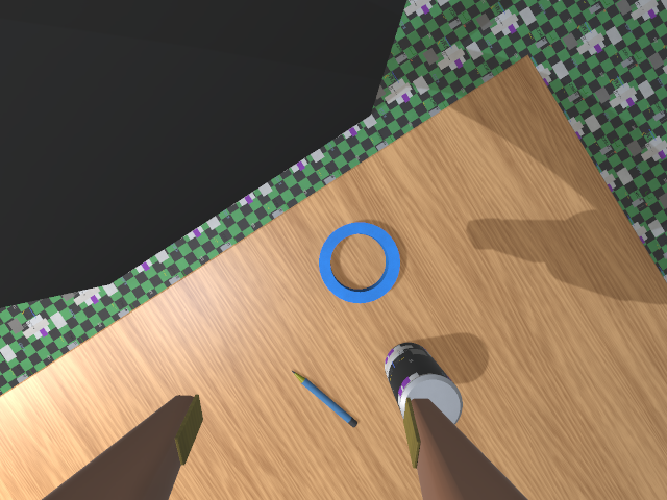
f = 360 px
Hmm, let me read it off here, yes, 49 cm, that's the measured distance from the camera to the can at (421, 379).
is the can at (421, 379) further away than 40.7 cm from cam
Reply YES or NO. YES.
